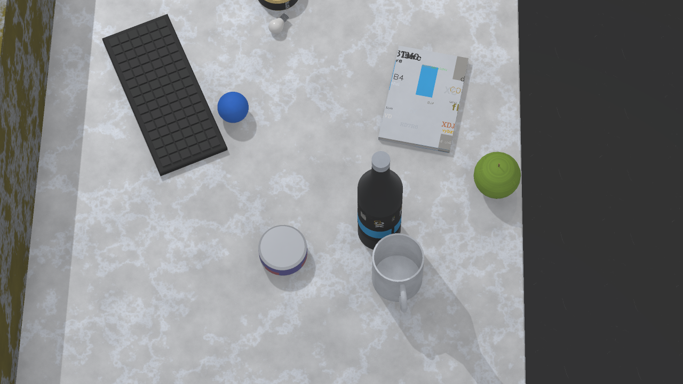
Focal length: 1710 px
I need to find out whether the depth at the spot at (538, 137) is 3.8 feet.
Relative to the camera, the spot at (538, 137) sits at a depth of 12.4 feet.
